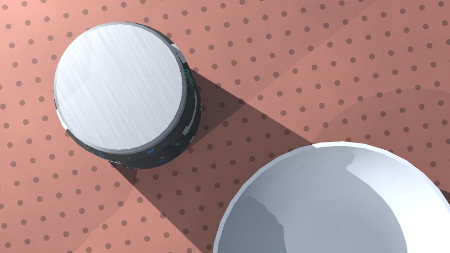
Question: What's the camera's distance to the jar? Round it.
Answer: Maybe 63 centimetres.

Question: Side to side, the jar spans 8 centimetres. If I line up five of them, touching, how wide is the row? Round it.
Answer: It works out to 40 centimetres.

